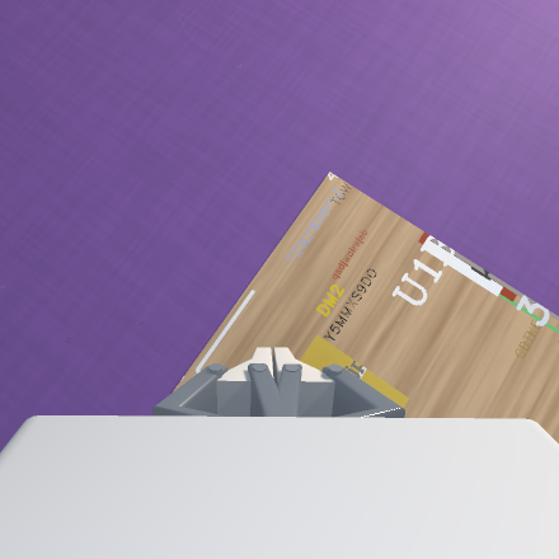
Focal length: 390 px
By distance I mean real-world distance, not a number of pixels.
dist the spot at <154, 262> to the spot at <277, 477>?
4.7 in
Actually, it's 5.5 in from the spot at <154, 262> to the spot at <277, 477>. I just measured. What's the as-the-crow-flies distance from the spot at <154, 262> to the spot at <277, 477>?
5.5 in
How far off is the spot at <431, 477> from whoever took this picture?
4 in
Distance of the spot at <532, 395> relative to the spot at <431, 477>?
5.4 in
